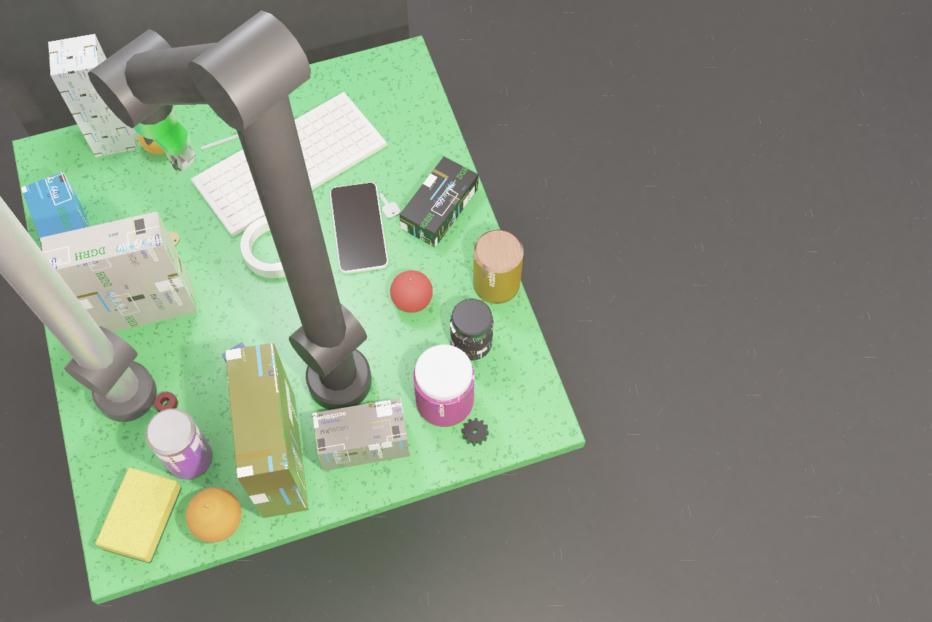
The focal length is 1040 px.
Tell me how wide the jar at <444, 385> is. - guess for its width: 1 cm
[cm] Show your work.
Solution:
Depth ≈ 144.5 cm
Endpoints: (414, 385), (473, 385)
Apparent size = 473 - 414 = 59 px
Actual size = depth * apparent size / focal length = 144.5 * 59 / 1040 = 8.2 cm
